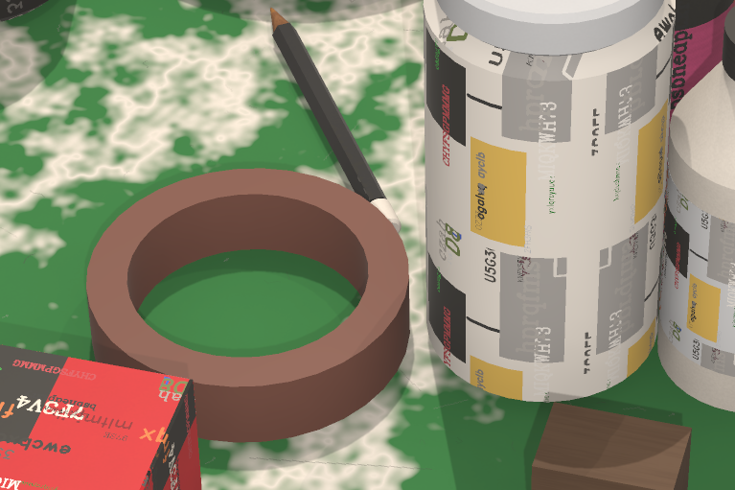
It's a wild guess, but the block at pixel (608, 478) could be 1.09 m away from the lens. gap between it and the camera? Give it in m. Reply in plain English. The block at pixel (608, 478) sits 0.908 m from the camera.
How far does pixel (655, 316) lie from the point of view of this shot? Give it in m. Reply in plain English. Pixel (655, 316) has a depth from the camera of 0.986 m.
